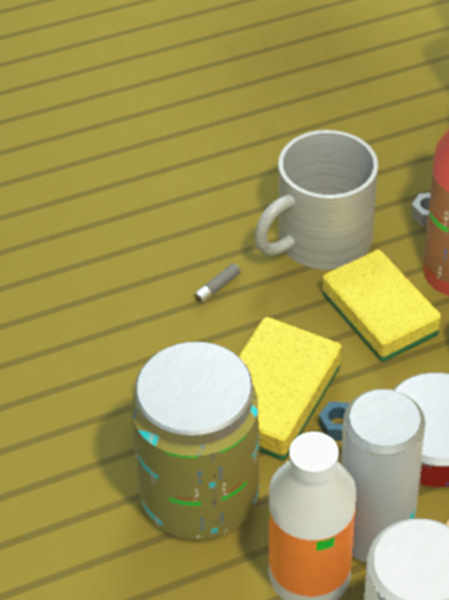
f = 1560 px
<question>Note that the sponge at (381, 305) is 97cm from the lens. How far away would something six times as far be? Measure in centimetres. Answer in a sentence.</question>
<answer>It works out to 582 cm.</answer>
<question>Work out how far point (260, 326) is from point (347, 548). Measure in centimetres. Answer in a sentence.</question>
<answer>Going straight from point (260, 326) to point (347, 548) covers 18 cm.</answer>
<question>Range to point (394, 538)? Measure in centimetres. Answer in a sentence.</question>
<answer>The distance between the lens and point (394, 538) is 76.4 cm.</answer>
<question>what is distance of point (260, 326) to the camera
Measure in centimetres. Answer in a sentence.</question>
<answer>Relative to the camera, point (260, 326) sits at a depth of 95.8 cm.</answer>
